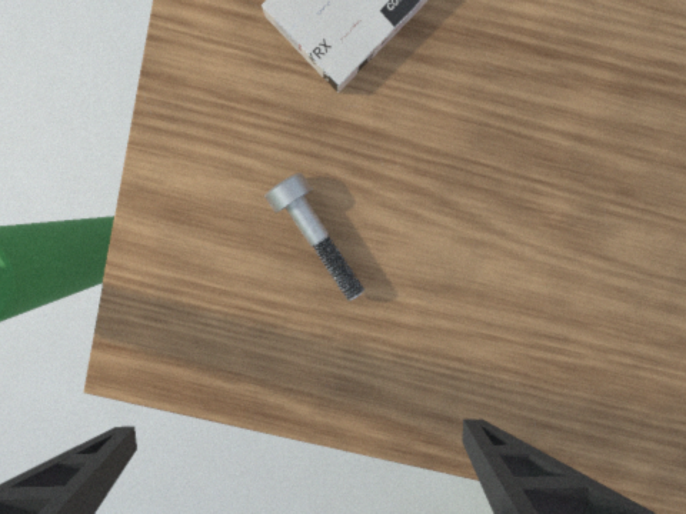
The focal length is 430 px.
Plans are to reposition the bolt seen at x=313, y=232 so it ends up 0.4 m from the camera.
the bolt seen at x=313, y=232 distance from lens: 0.36 m
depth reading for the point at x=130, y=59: 1.09 m
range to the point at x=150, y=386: 0.41 m
